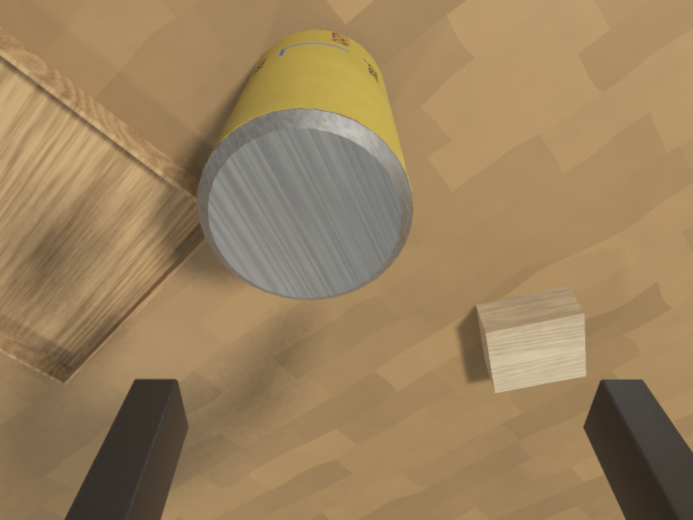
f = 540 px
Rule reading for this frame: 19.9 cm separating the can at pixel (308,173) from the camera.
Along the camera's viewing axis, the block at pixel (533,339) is 40.9 cm out.
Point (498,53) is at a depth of 32.8 cm.
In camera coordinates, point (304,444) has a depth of 52.6 cm.
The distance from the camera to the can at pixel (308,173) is 19.9 cm.
